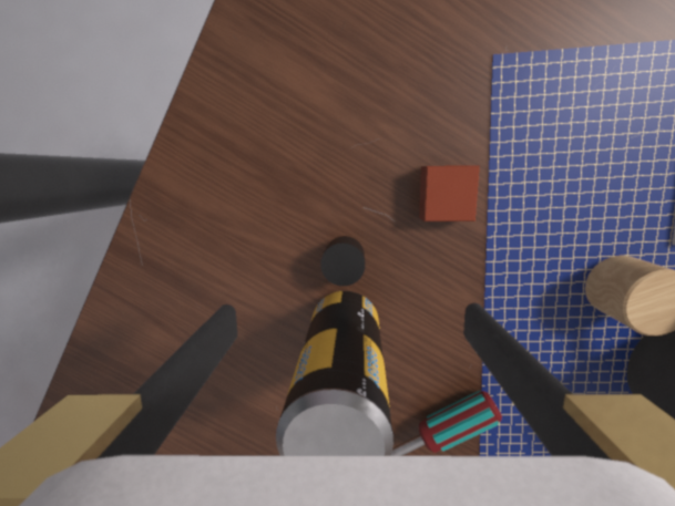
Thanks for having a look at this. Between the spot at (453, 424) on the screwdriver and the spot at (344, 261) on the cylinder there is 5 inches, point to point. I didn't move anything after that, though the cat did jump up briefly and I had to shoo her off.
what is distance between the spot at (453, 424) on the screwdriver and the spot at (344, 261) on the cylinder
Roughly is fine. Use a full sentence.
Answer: The direct distance between the spot at (453, 424) on the screwdriver and the spot at (344, 261) on the cylinder works out to 5 inches.
